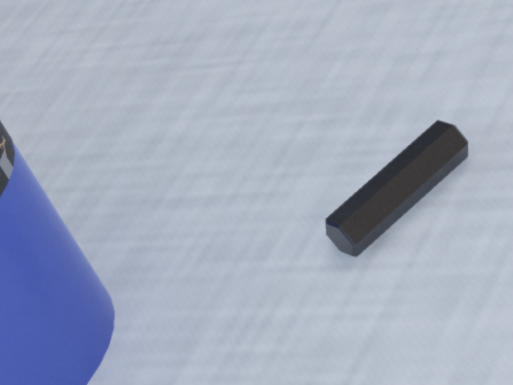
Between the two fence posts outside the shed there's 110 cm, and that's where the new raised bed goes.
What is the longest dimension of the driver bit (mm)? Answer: 33 millimeters
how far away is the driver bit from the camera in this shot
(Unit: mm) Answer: 364 millimeters
